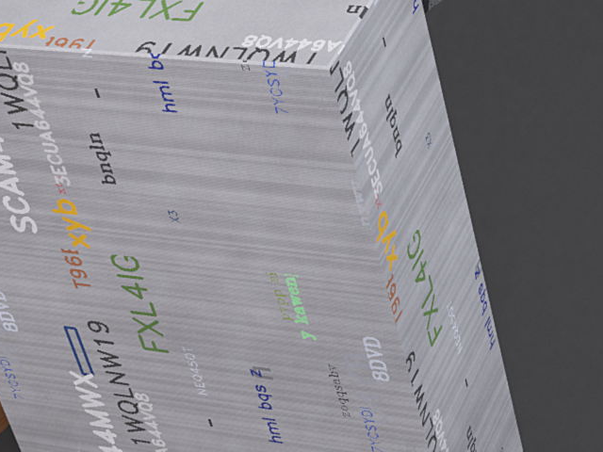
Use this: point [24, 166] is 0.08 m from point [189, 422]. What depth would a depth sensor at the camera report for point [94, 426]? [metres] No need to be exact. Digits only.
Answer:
0.56
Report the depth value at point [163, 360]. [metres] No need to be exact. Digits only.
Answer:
0.53
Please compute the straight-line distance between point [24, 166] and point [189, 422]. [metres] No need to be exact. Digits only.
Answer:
0.08
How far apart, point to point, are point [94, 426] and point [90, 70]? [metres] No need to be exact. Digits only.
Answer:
0.12
